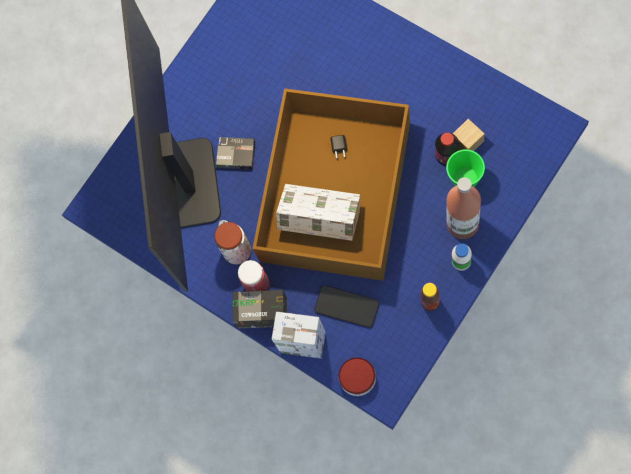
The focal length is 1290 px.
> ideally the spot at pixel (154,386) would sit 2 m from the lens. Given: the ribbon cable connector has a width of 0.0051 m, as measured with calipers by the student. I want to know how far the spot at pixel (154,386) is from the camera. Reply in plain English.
Seen from the camera, the spot at pixel (154,386) lies at a depth of 3.68 m.
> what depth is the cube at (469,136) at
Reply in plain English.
The cube at (469,136) sits 3.07 m from the camera.
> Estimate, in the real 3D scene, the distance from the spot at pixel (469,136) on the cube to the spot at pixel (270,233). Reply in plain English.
The distance from the spot at pixel (469,136) on the cube to the spot at pixel (270,233) is 0.53 m.
